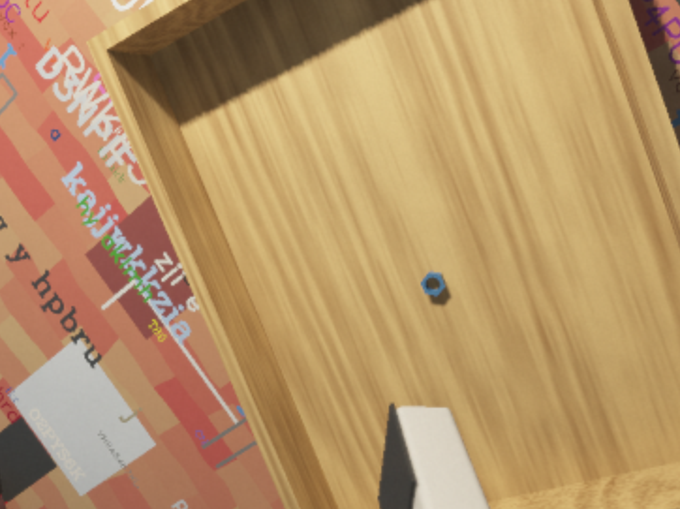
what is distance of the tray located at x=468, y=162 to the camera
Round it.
0.34 m.
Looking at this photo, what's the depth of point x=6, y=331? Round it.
0.43 m.
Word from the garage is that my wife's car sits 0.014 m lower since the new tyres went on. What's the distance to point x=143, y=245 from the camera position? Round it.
0.39 m.
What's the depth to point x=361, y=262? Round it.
0.36 m.
